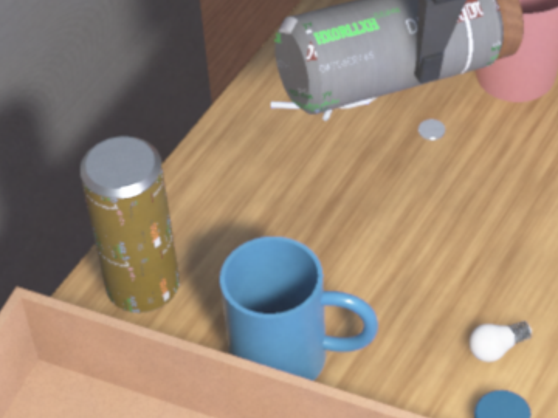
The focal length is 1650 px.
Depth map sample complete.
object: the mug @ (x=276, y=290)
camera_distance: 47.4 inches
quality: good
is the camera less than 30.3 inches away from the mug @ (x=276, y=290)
No
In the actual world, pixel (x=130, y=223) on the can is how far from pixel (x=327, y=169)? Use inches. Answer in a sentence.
The Euclidean distance from pixel (x=130, y=223) on the can to pixel (x=327, y=169) measures 8.8 inches.
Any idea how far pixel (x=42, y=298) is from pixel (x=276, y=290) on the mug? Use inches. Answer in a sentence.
From pixel (x=276, y=290) on the mug to pixel (x=42, y=298) it is 6.7 inches.
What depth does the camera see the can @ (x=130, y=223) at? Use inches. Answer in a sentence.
Seen from the camera, the can @ (x=130, y=223) lies at a depth of 45.5 inches.
